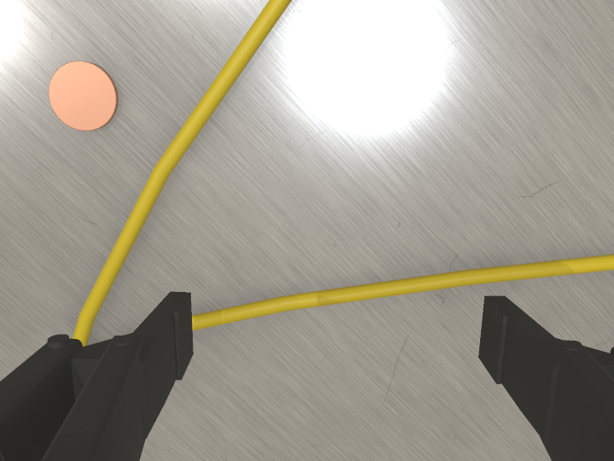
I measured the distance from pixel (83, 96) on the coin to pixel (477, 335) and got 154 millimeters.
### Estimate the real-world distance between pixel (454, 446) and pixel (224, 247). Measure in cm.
around 11.4 centimeters

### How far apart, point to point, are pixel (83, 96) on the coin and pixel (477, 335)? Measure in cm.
15.4 centimeters

